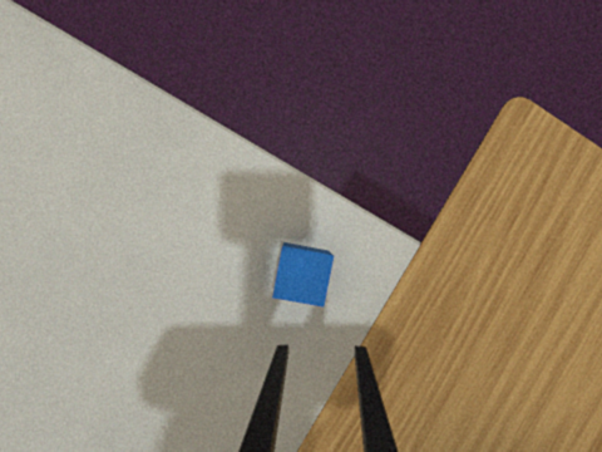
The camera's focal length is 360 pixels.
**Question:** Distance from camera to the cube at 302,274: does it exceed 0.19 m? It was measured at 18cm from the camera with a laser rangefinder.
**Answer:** No

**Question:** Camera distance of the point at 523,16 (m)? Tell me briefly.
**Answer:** The camera is 0.865 m from the point at 523,16.

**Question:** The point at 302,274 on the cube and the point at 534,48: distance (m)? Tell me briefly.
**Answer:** 1.013 m

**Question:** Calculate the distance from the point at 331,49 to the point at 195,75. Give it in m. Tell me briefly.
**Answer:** It comes to 0.327 m.

